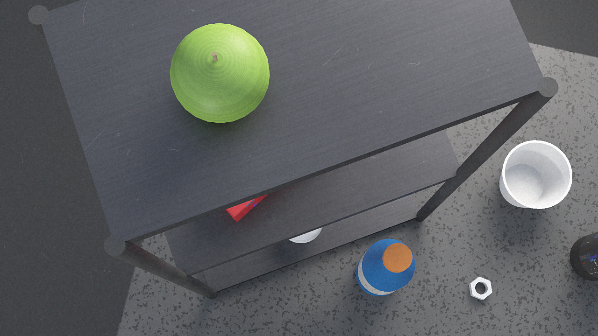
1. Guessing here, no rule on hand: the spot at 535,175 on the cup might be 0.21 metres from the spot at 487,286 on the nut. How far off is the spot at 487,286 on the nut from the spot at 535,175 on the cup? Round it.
0.16 metres
